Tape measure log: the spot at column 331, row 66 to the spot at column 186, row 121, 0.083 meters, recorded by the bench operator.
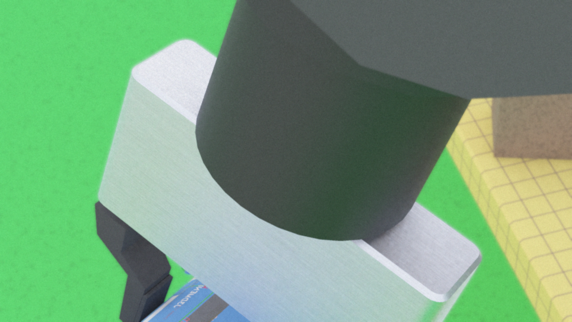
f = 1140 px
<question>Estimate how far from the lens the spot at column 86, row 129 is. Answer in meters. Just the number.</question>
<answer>1.845</answer>
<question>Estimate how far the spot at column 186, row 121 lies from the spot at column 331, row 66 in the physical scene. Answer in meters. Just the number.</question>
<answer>0.083</answer>
